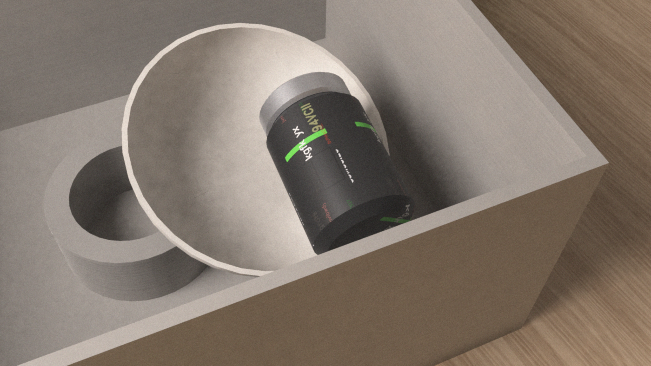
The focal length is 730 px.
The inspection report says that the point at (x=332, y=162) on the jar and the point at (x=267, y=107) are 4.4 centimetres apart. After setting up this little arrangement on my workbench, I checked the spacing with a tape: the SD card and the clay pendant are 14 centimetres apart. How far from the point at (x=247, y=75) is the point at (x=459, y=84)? 10.2 centimetres.
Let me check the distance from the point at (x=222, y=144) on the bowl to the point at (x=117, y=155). 5.6 centimetres.
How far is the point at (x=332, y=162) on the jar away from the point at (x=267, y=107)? 4.4 centimetres.
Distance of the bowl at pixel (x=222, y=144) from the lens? 34.4 centimetres.
